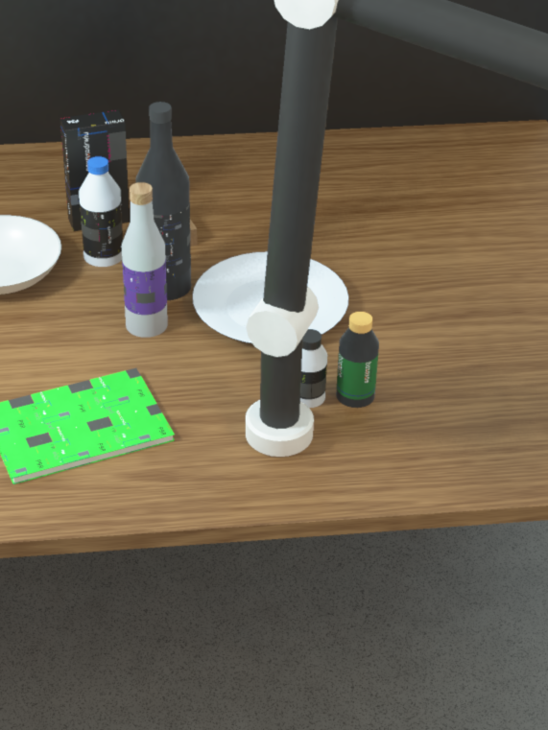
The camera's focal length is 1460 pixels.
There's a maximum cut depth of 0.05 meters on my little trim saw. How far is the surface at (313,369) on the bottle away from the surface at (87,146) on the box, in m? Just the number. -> 0.55
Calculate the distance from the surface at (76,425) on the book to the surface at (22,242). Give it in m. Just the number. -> 0.43
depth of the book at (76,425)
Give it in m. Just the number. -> 1.91
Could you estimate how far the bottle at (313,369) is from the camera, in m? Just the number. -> 1.92
